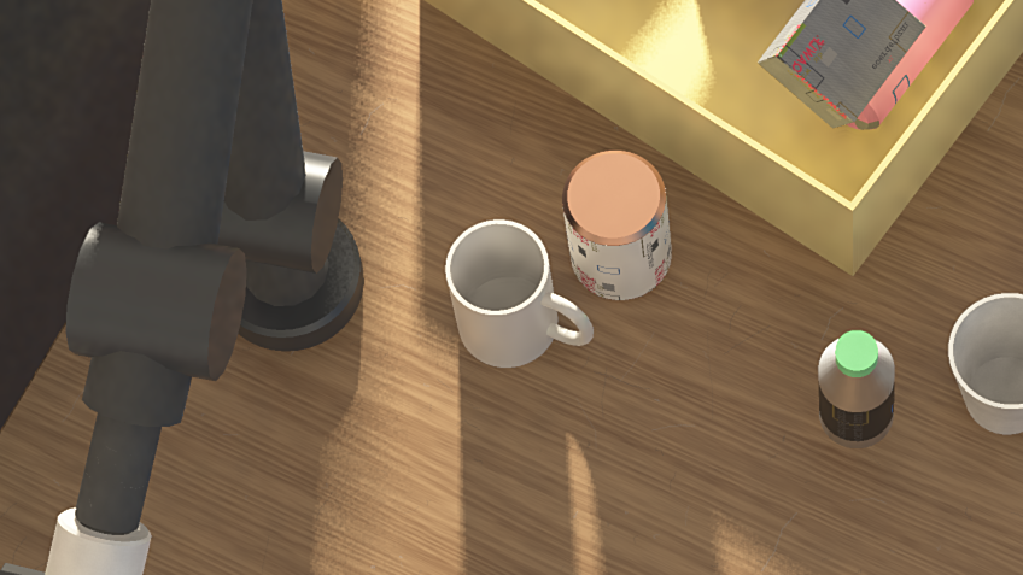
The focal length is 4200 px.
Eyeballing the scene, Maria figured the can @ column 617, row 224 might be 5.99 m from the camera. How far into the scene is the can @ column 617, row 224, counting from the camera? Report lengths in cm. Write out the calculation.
Real span ≈ 7.3 cm
Endpoints: (567, 233), (668, 217)
Span in the image = √((668 - 567)² + (233 - 217)²) = 102 px
Depth = focal length · real span / span in the image = 4200 · 7.3 / 102 = 300.6 cm
